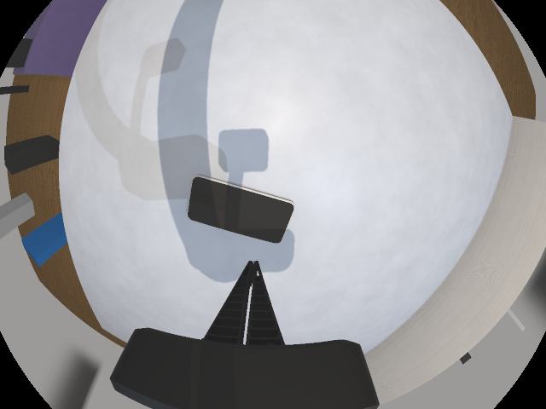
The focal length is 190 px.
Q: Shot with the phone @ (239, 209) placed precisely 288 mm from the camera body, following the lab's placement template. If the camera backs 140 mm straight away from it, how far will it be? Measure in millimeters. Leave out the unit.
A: 428
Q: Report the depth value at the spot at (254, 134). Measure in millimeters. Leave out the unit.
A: 256
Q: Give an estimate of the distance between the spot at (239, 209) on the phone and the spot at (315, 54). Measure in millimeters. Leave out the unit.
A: 268
